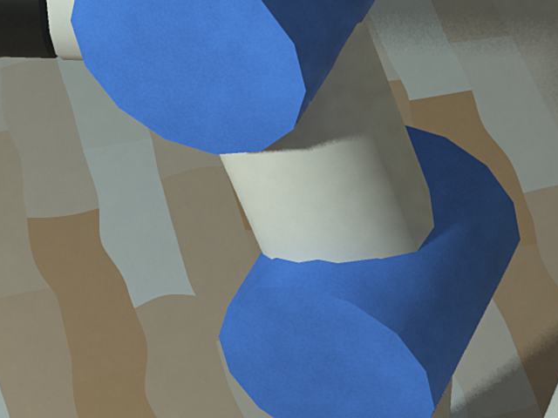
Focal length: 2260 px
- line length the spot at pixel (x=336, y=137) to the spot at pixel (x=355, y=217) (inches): 1.2
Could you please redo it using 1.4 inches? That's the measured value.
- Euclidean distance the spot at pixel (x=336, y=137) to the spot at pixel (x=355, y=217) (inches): 1.4
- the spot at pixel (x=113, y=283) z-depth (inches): 45
